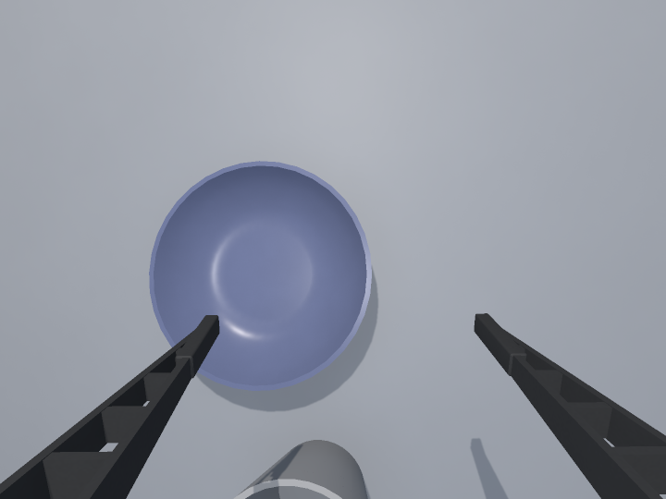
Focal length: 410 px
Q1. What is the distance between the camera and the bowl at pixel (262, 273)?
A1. 27.5 centimeters

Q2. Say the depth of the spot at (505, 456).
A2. 25.1 centimeters

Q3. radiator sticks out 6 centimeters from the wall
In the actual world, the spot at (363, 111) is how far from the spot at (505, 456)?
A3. 23.8 centimeters

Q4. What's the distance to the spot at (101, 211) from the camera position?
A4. 29.8 centimeters

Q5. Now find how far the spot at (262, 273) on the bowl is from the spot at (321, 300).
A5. 4.4 centimeters

